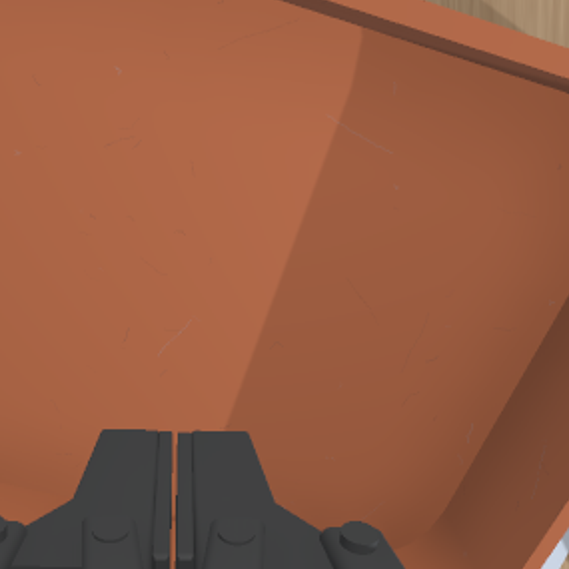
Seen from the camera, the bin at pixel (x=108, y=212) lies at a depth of 22.7 centimeters.
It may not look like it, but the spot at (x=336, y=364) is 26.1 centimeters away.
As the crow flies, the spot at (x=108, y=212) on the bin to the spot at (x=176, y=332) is 5.1 centimeters.
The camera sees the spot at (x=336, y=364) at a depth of 26.1 centimeters.
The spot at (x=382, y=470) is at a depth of 28.2 centimeters.
